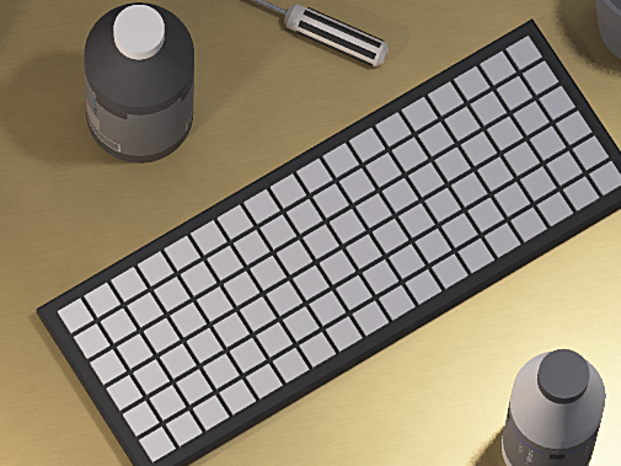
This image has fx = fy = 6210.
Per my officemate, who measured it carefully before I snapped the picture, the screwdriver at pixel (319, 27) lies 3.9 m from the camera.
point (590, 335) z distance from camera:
3.9 m.
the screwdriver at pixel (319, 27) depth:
3.9 m.
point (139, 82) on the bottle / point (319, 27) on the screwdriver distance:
0.2 m.
